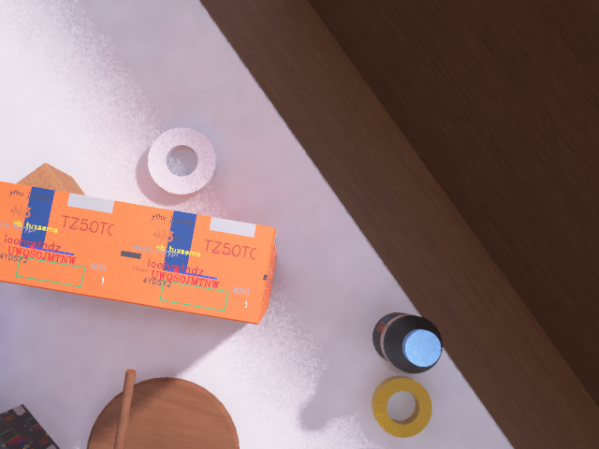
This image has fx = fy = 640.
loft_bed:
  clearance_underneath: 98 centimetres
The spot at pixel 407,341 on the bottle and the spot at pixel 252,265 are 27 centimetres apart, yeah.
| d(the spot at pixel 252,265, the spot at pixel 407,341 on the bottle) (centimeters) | 27 |
